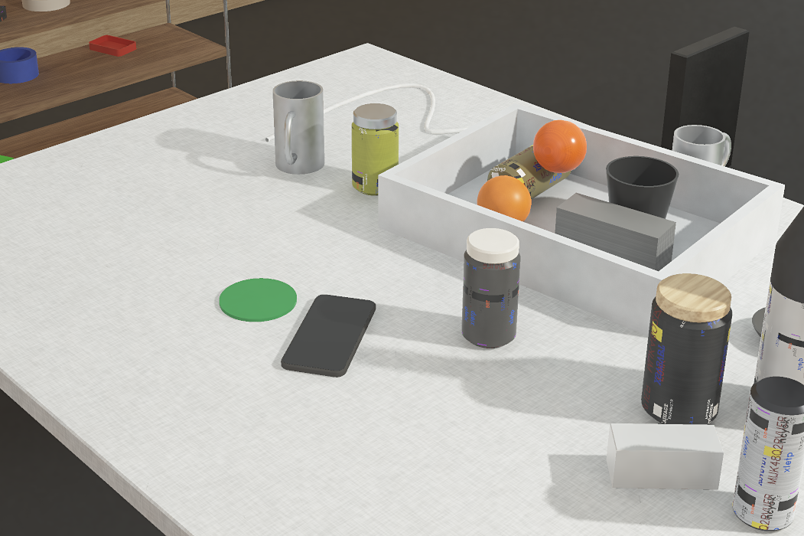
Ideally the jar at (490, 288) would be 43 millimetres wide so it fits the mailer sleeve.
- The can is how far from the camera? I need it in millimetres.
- 1093 millimetres.
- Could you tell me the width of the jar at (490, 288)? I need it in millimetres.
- 58 millimetres.
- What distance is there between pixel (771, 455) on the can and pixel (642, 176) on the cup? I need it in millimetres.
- 585 millimetres.
